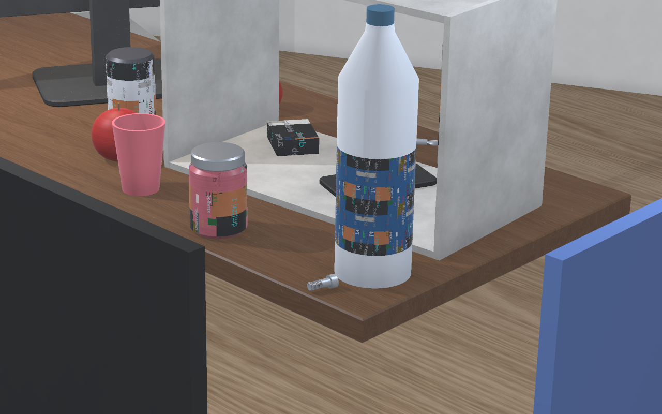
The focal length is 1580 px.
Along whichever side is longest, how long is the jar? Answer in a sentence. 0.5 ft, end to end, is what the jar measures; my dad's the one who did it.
The longest visible dimension of the jar is 0.5 ft.
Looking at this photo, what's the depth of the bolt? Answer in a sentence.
The distance between the lens and the bolt is 7.6 ft.
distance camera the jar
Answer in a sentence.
The depth of the jar is 8 ft.
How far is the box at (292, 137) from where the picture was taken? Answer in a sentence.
The box at (292, 137) has a depth from the camera of 9.1 ft.
